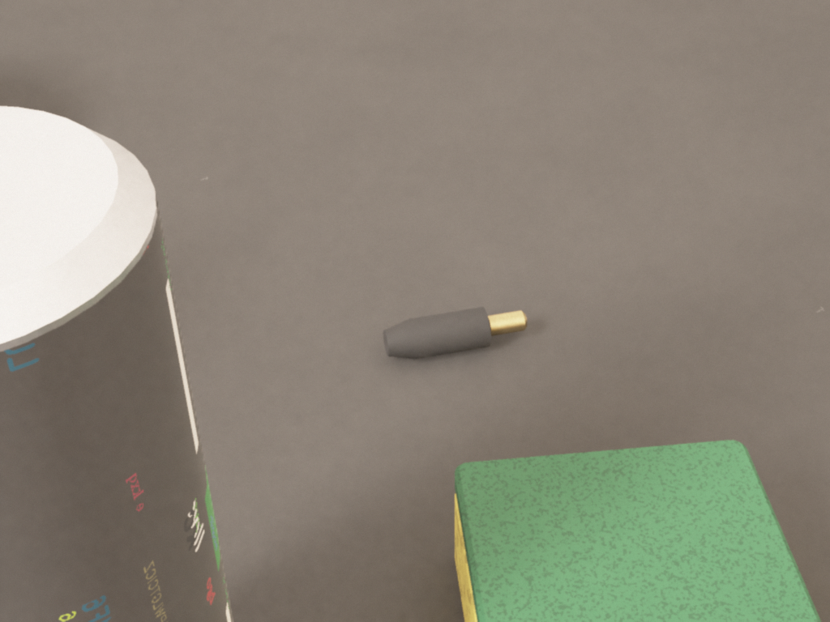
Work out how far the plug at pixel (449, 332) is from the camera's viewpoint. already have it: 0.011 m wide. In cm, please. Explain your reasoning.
Real size ≈ 1.1 cm, as given
Endpoints: (452, 311), (458, 351)
Size in the image = √((458 - 452)² + (351 - 311)²) = 40 px
Focal length ≈ 1240 px
Distance from the camera = focal length × real size / size in the image = 1240 × 1.1 / 40 = 34.1 cm
